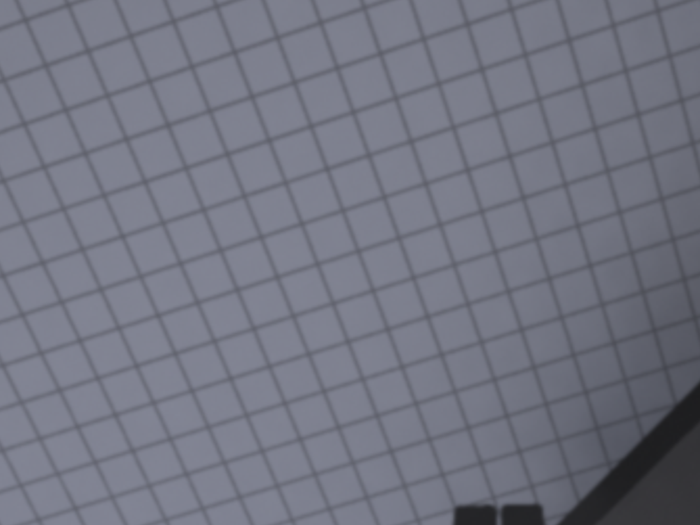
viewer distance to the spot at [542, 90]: 0.17 metres.
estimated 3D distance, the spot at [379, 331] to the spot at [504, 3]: 0.07 metres.
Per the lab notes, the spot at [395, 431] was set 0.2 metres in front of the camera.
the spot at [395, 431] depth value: 0.2 metres.
